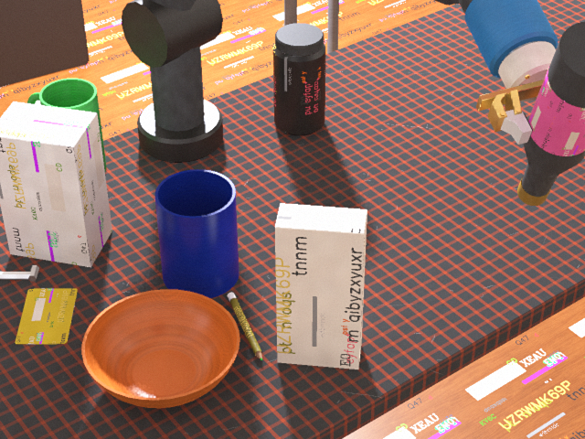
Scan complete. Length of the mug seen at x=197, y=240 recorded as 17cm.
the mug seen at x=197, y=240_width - 10.4cm
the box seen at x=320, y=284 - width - 10.6cm
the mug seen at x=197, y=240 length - 17cm
